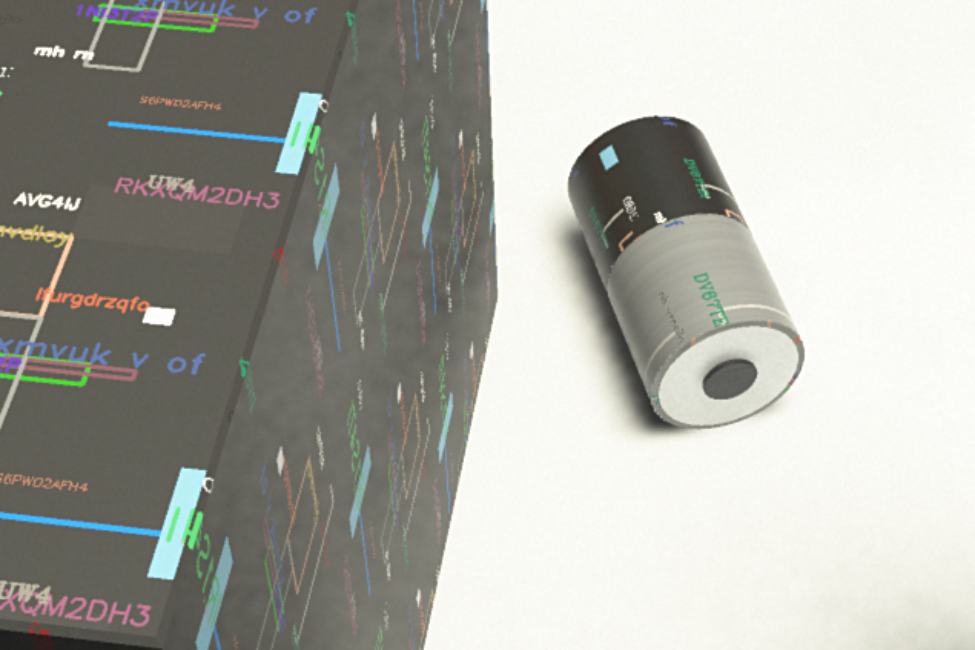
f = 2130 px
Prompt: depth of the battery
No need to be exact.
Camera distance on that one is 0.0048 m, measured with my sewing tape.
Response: 0.0048 m can't be right. It looks like about 0.43 m.

